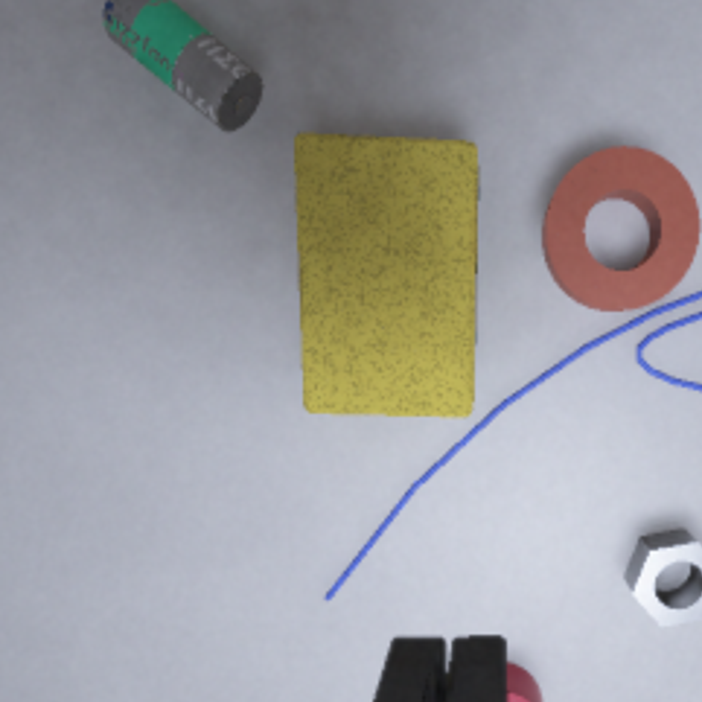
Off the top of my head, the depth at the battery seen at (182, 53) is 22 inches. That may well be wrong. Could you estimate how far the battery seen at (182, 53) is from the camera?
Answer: 10.6 inches.
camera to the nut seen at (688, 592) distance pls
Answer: 9.4 inches.
